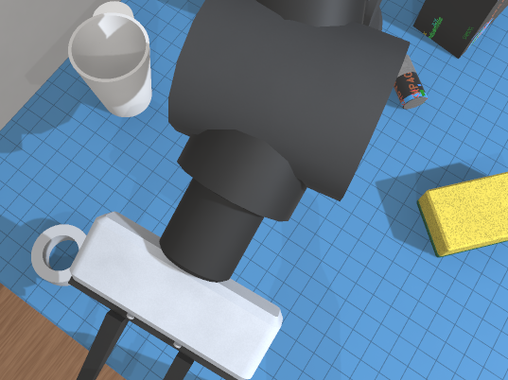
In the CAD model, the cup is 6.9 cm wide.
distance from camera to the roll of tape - 53.8 cm
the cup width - 6.9 cm
